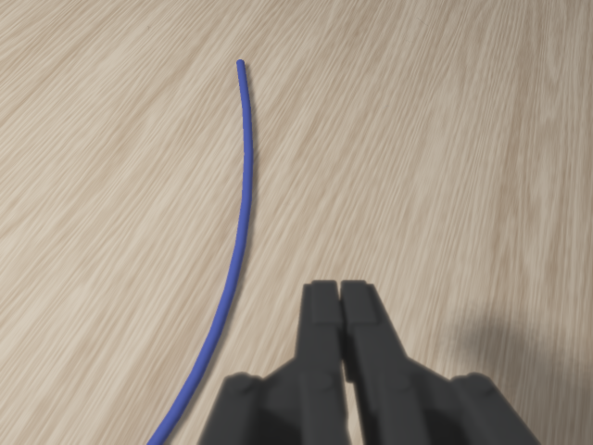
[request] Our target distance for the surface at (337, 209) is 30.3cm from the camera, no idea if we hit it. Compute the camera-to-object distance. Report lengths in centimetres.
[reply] 22.3
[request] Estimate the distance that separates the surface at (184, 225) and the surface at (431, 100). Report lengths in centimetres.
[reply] 19.1
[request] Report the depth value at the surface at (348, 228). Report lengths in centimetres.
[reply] 21.8
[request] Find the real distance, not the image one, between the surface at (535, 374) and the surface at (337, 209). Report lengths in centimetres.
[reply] 13
